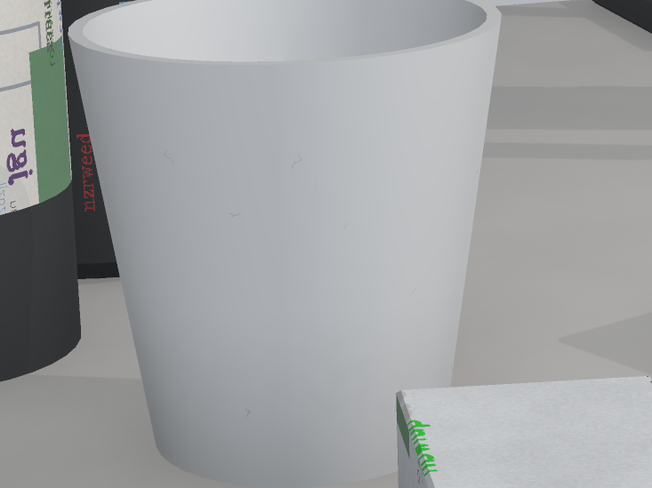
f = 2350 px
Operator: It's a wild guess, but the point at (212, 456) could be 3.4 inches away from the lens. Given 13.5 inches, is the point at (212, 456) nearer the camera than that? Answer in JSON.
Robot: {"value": false}
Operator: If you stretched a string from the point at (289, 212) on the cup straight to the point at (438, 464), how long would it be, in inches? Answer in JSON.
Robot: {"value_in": 3}
